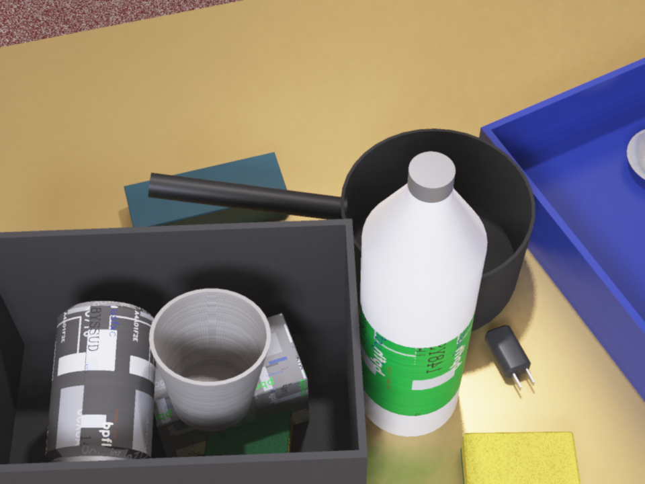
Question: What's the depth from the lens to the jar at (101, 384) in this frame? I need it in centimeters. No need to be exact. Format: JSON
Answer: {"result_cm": 81}

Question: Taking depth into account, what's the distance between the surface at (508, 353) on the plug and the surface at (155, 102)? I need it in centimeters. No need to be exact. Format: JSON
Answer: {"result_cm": 46}

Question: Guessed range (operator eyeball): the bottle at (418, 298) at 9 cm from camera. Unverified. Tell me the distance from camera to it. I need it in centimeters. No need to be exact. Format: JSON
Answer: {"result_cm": 76}

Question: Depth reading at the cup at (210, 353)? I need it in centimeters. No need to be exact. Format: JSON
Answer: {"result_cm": 88}

